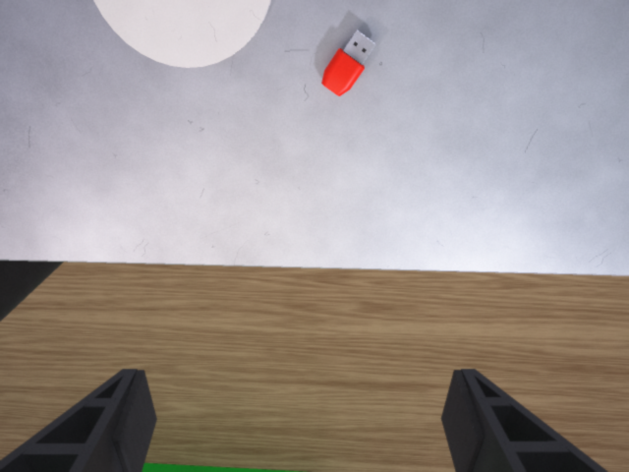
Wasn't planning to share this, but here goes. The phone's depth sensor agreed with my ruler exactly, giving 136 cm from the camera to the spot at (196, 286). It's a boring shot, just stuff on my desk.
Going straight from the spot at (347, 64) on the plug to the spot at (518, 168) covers 11.4 cm.
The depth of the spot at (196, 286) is 136 cm.
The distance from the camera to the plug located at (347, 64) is 24.3 cm.
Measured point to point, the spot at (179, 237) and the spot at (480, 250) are 19 cm apart.
